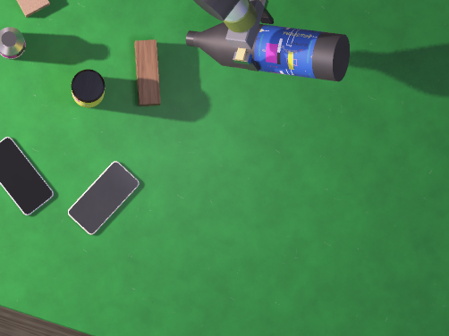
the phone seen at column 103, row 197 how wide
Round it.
Roughly 7 centimeters.
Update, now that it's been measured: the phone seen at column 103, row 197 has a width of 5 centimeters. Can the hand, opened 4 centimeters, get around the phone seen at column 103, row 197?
No.
